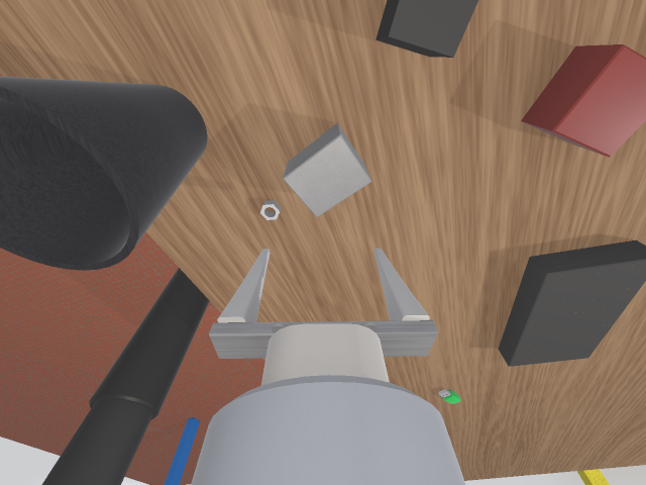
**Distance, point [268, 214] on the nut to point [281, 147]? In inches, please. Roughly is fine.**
Approximately 2in.

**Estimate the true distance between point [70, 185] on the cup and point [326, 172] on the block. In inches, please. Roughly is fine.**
Roughly 5in in a straight line.

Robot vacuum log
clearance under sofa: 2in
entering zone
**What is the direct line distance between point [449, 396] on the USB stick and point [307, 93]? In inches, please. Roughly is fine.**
Somewhere around 17in.

